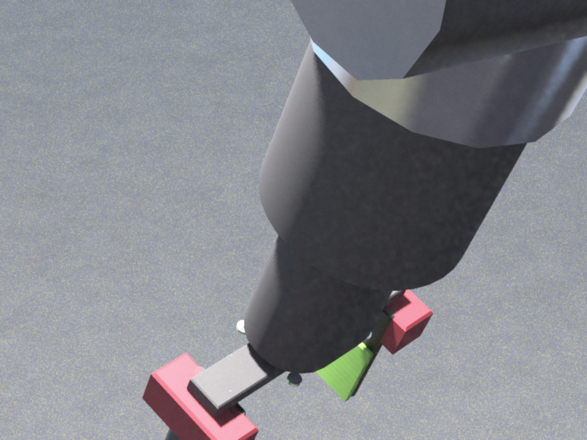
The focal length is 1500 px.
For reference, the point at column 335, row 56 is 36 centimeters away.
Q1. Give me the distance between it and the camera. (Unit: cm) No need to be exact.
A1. 36 centimeters.

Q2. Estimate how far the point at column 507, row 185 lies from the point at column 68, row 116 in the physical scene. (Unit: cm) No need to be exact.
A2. Around 94 centimeters.

